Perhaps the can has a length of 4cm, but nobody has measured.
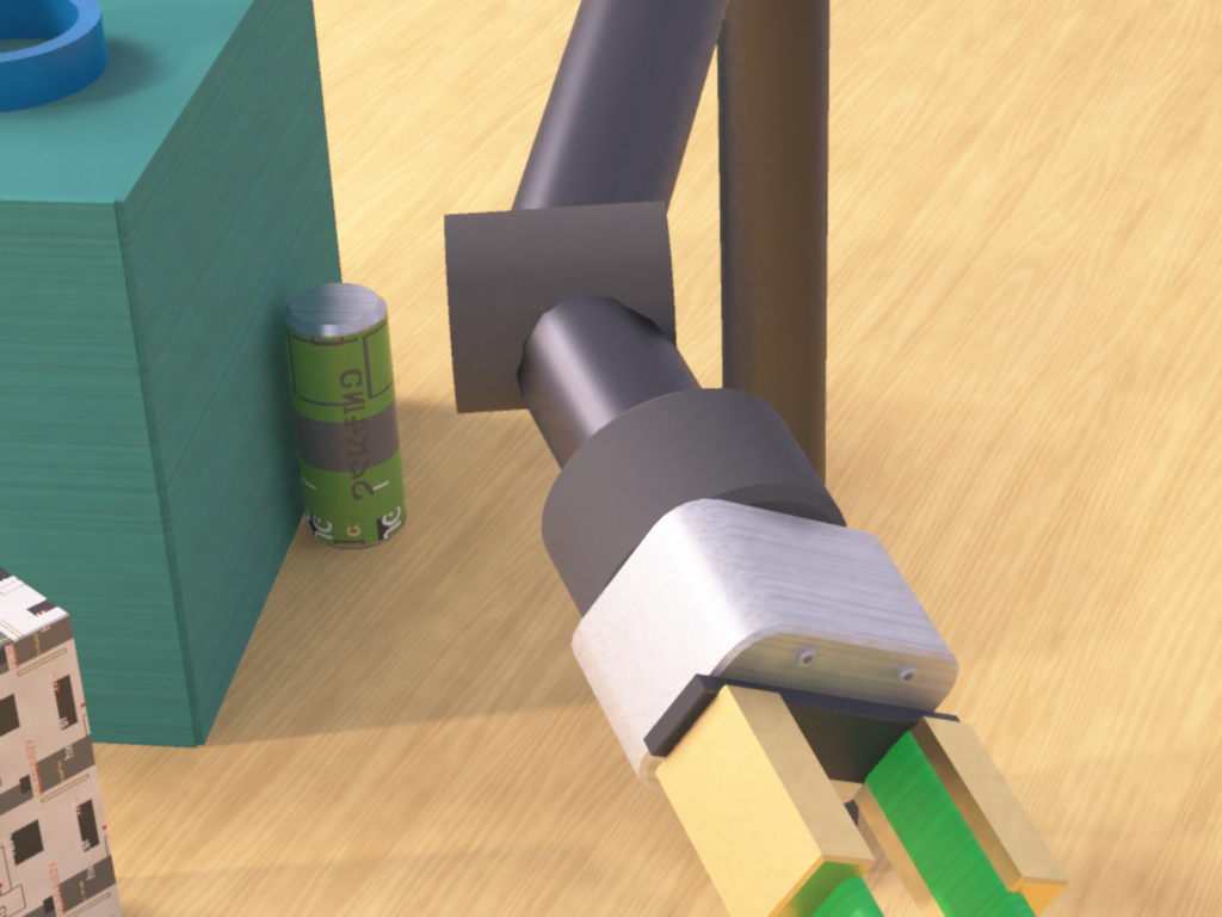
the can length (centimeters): 14
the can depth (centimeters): 138
